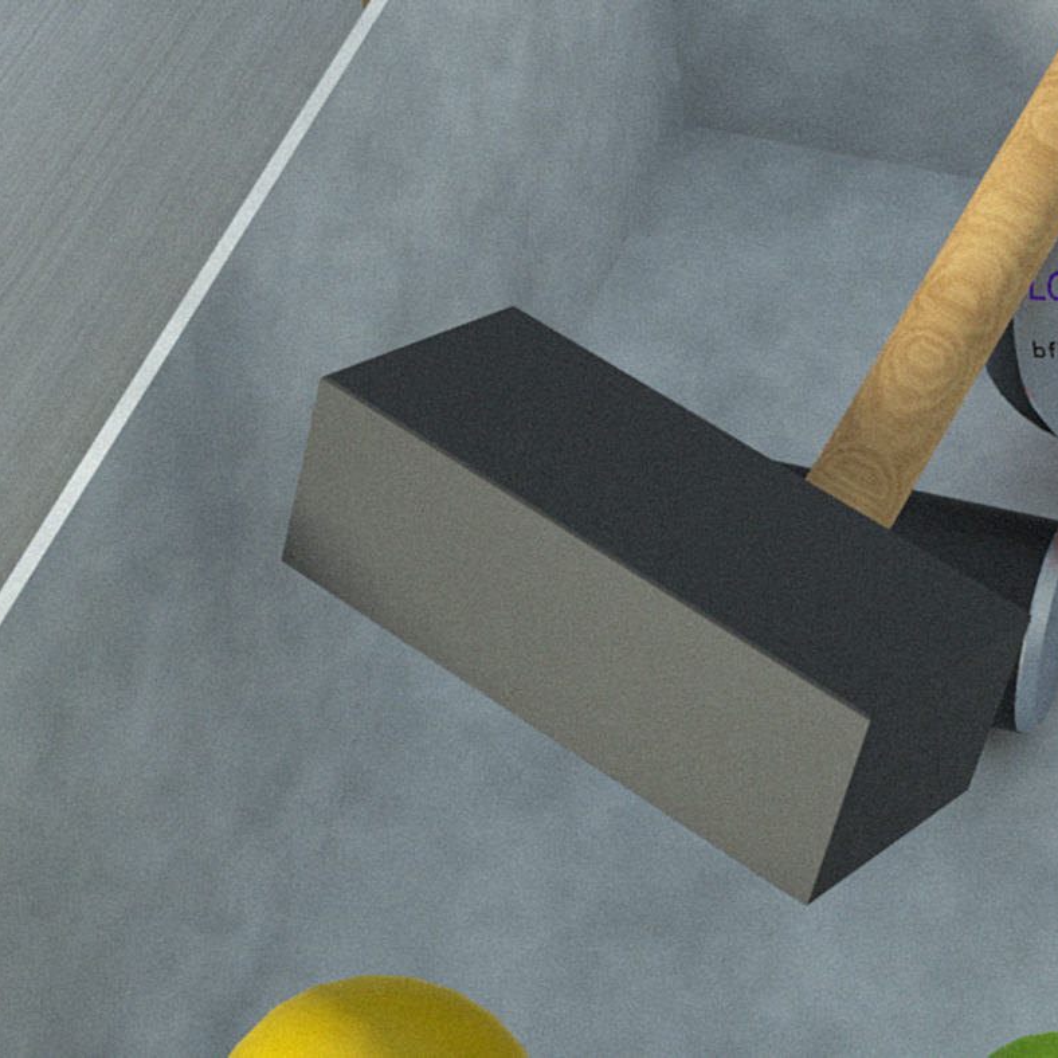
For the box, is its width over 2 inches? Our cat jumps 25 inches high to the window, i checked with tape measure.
yes

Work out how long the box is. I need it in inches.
7

